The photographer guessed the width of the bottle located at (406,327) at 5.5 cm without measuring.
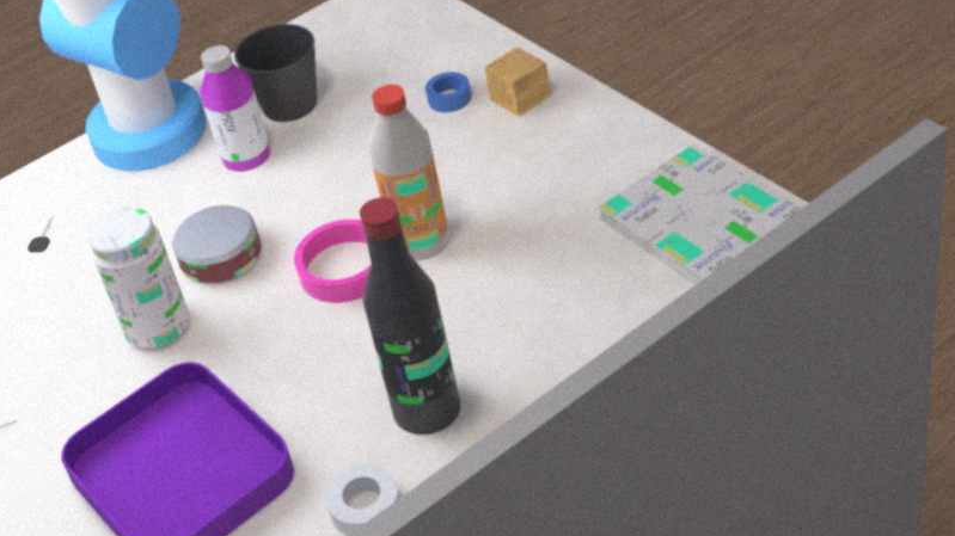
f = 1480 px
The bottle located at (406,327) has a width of 5.8 cm.
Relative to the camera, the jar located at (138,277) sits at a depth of 133.5 cm.
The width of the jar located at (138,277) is 6.3 cm.
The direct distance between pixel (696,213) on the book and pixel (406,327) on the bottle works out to 35.5 cm.
